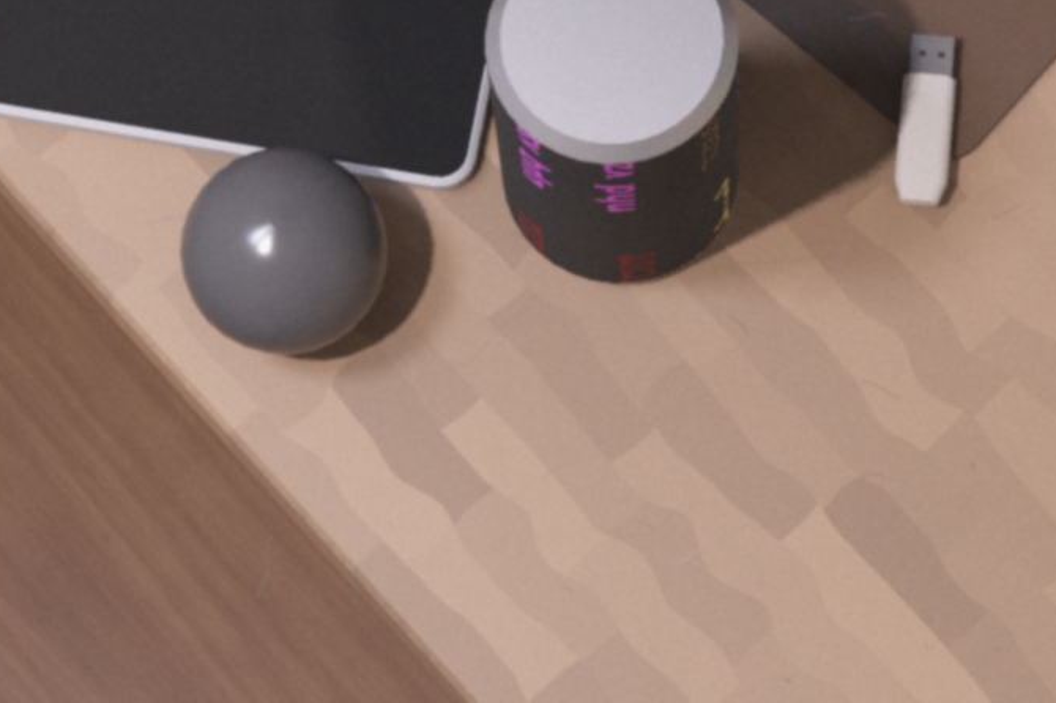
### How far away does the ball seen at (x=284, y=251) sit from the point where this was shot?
5 ft.

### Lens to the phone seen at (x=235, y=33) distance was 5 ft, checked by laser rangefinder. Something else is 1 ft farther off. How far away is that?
6 ft.

